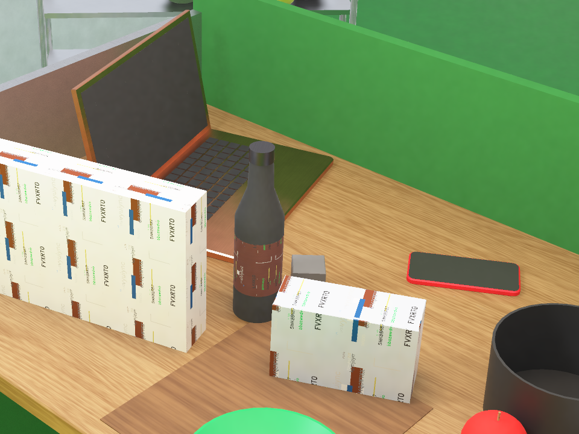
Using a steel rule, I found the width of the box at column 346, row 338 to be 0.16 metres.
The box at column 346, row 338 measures 0.16 metres across.
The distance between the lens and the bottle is 1.84 metres.
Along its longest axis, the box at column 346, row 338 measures 0.23 metres.
